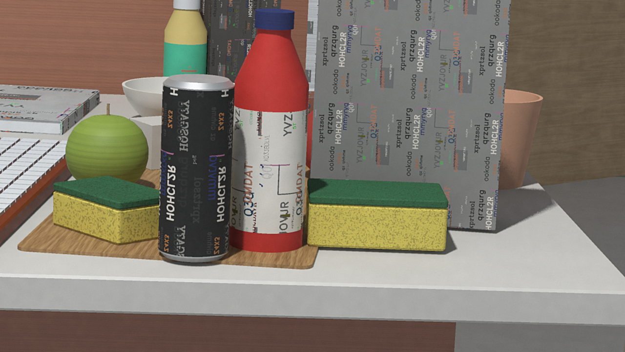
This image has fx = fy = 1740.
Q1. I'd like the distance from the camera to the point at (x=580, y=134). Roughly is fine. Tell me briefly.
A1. About 6.2 metres from the camera.

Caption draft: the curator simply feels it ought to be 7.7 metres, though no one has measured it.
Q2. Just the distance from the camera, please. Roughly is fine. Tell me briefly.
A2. I'd estimate 6.2 metres.

